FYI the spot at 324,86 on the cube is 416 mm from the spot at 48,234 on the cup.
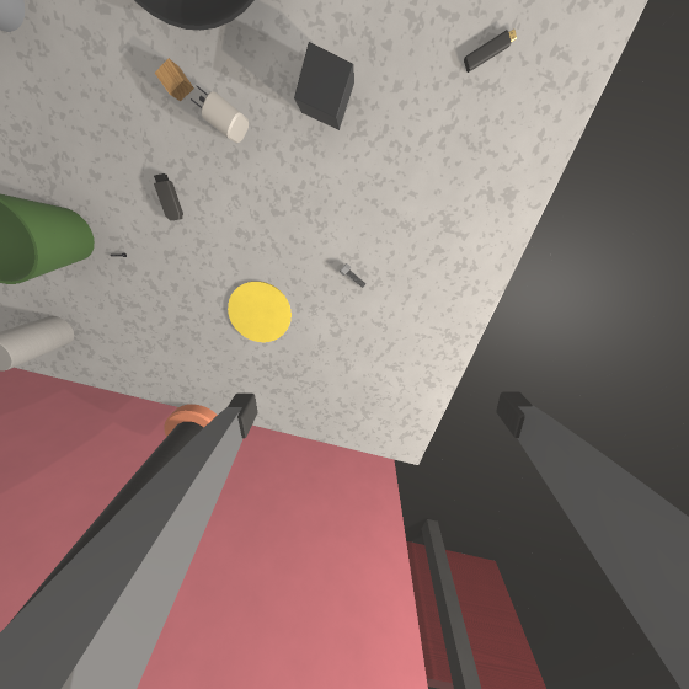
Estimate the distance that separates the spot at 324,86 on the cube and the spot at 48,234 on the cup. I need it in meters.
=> 0.416
